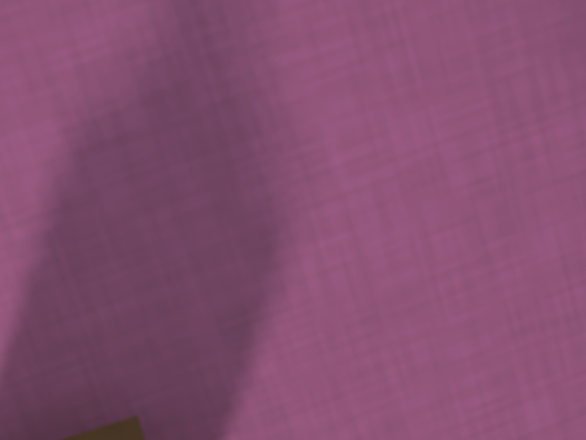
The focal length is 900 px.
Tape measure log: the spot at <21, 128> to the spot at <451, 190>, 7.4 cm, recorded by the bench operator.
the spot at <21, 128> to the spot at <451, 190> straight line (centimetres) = 7.4
